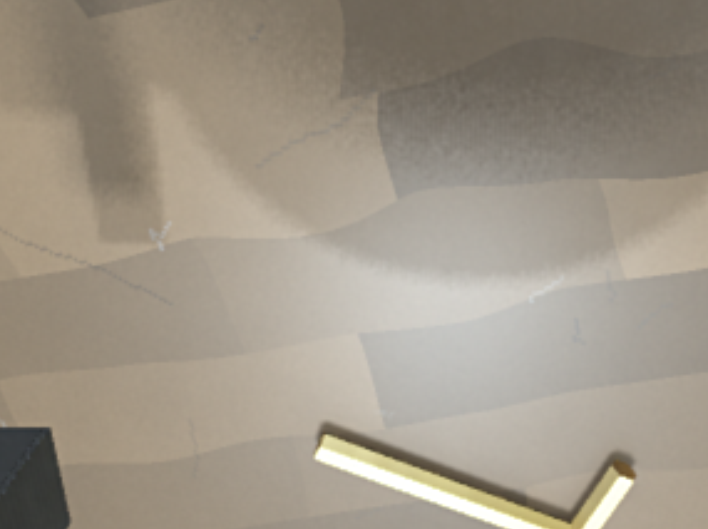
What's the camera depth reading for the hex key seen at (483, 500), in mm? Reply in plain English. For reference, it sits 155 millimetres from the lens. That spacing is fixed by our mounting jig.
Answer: The depth is 155 millimetres.
